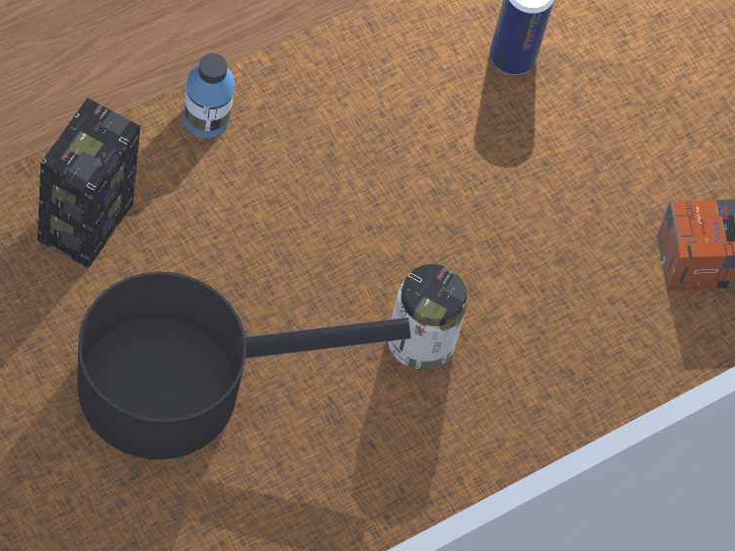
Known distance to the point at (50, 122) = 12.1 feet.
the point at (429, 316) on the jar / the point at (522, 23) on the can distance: 1.1 feet.
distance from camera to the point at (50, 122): 12.1 feet.
